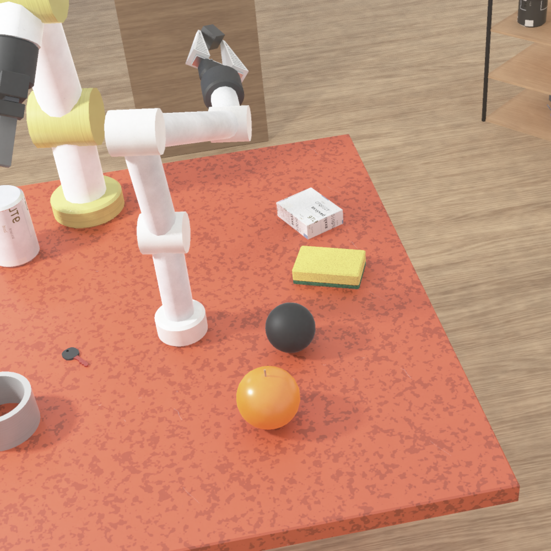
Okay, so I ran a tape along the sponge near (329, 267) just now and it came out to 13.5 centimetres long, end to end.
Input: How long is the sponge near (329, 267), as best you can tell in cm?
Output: 13.5
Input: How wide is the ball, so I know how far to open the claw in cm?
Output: 8.7
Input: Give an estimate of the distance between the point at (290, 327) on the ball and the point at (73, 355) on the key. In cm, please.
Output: 40.8
